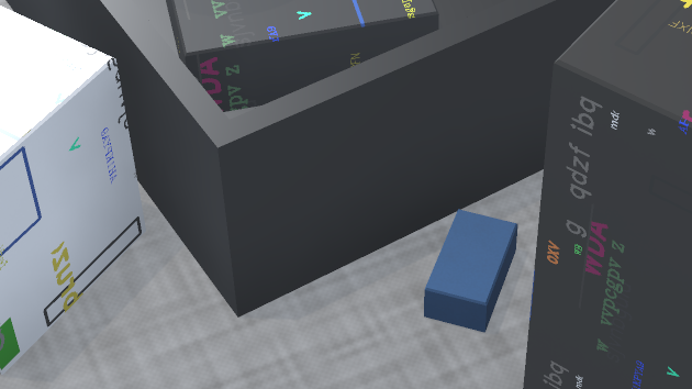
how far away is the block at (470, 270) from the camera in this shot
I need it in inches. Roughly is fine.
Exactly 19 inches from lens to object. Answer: 19 inches.
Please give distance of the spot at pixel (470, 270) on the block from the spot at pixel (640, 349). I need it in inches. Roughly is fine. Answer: 4 inches.
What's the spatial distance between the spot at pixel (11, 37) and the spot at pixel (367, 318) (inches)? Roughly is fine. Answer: 5 inches.
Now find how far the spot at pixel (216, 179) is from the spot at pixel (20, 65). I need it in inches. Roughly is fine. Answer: 3 inches.
